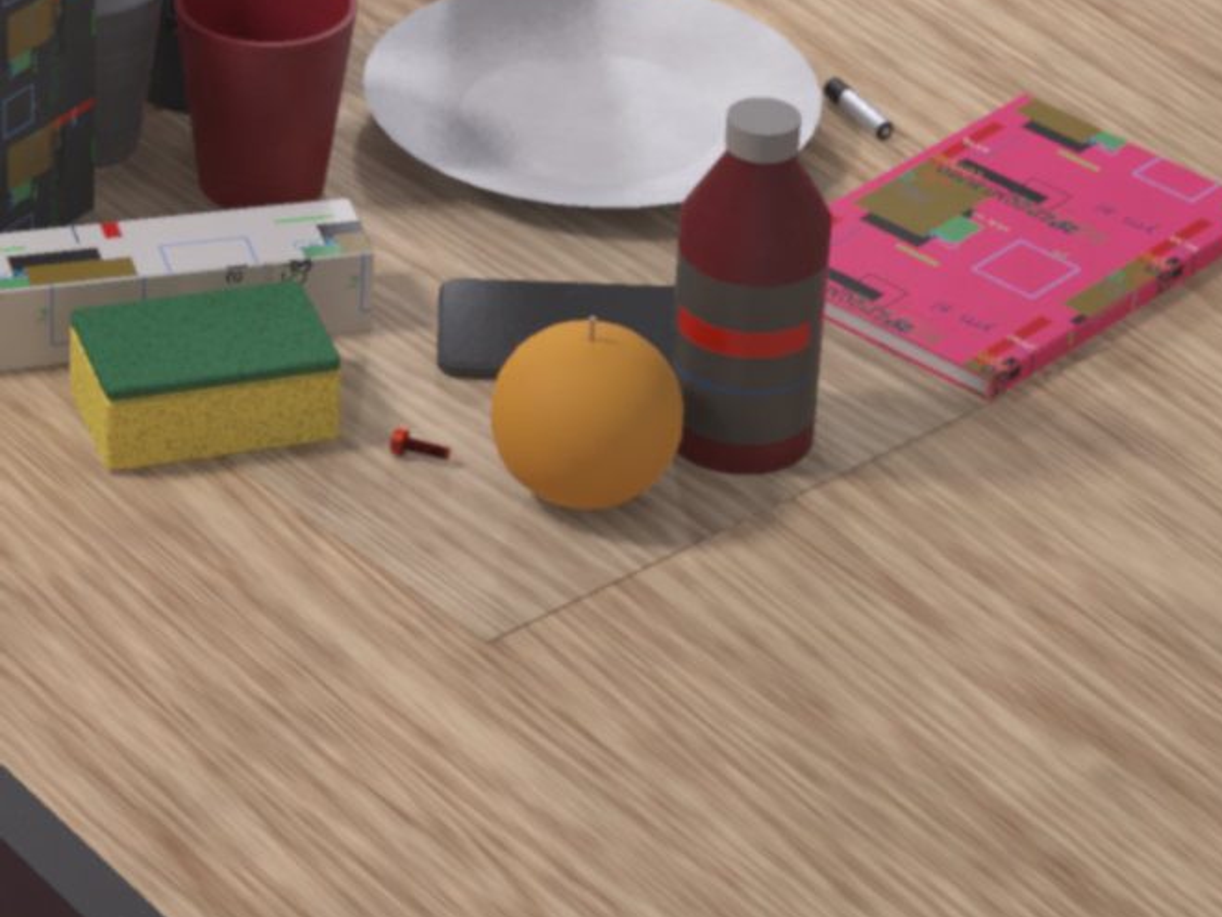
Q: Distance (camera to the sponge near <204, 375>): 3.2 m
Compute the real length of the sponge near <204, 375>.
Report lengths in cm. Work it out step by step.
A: Distance = 320.0 cm, as given
Opposite edges: (73, 392), (339, 357)
Size in pixels = sqrt((339 - 73)^2 + (392 - 357)^2) = 268 px
Focal length ≈ 5650 px
Physical size = distance * size in pixels / focal length = 320.0 * 268 / 5650 = 15.2 cm
